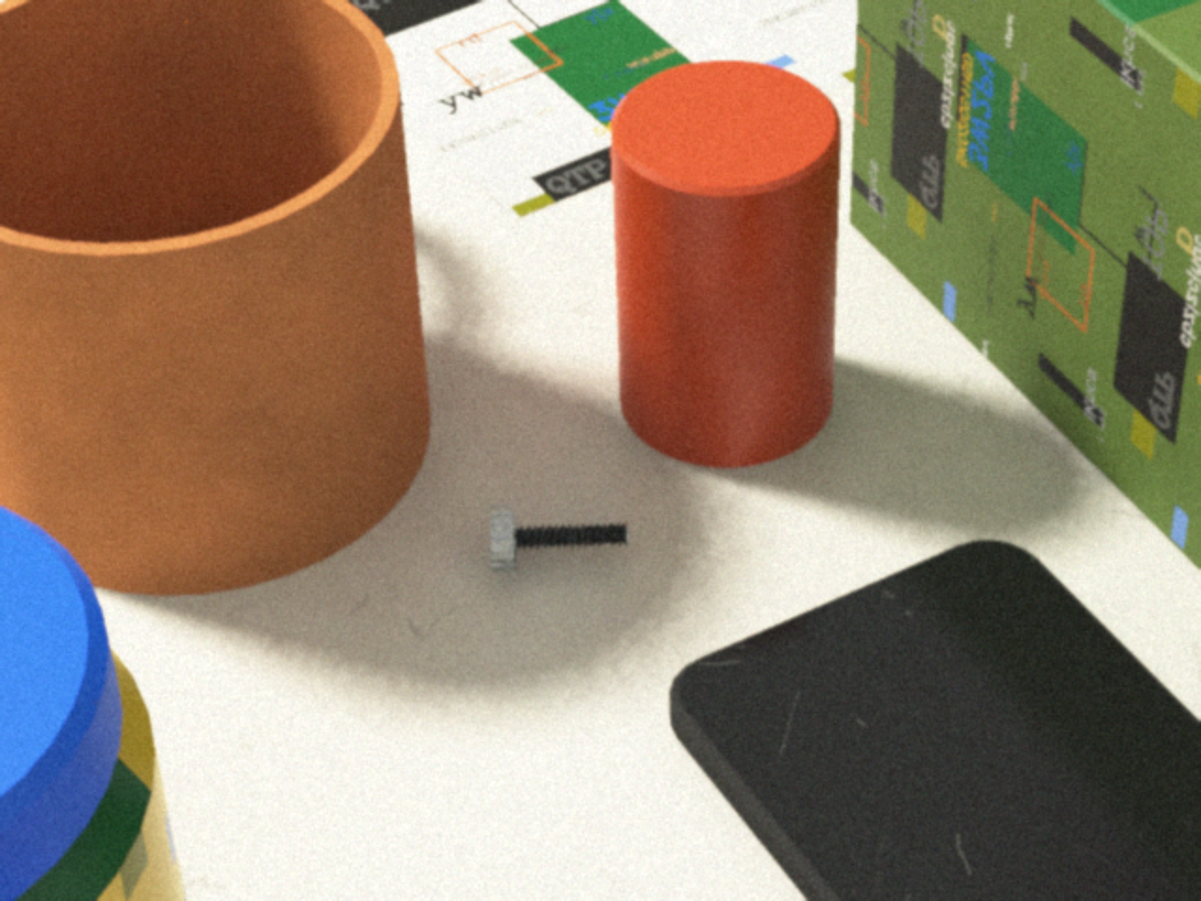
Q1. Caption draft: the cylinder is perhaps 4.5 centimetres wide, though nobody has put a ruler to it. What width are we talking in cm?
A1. 4 centimetres

